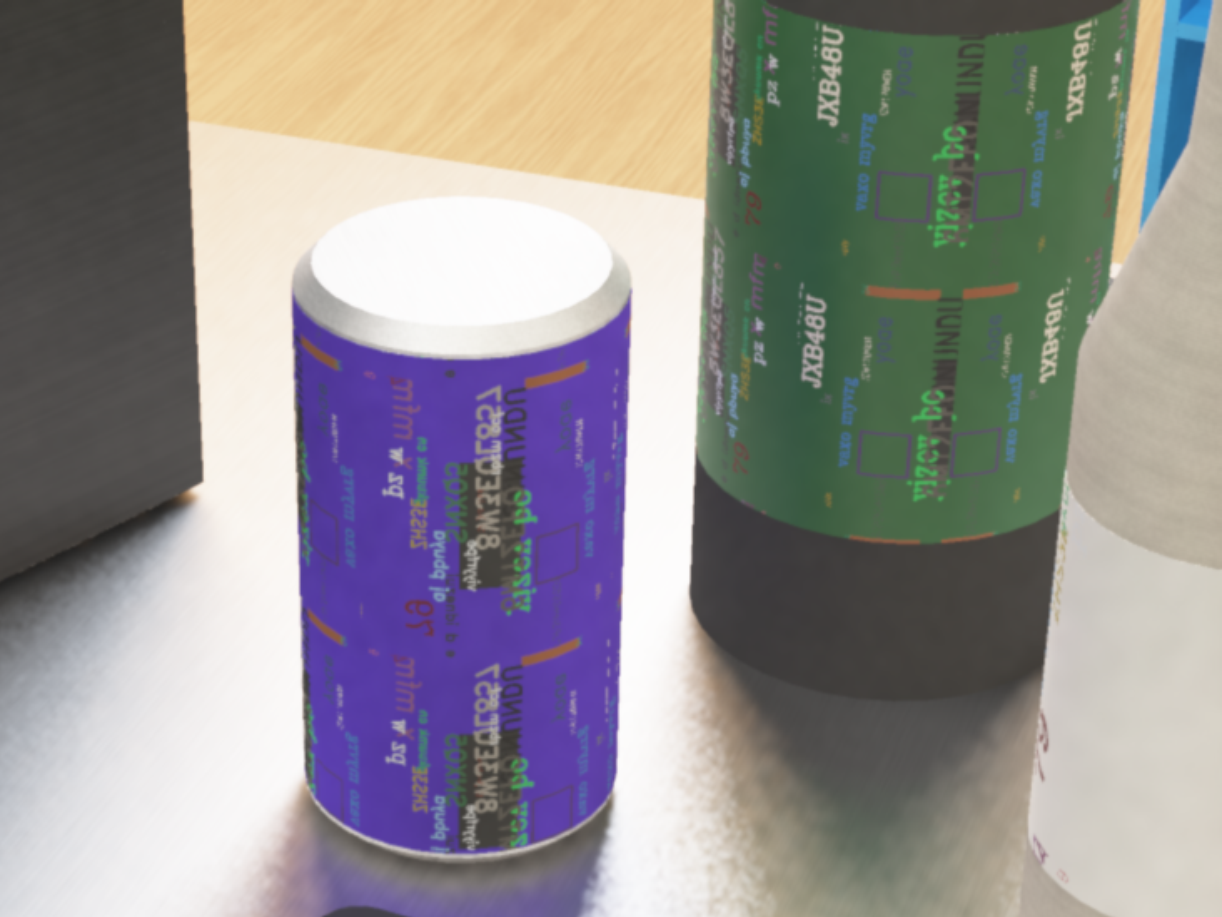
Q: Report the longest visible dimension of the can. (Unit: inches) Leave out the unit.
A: 5.2
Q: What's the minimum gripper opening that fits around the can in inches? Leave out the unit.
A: 2.5
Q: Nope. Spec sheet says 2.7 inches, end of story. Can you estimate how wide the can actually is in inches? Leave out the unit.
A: 2.7
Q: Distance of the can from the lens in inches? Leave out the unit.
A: 26.2
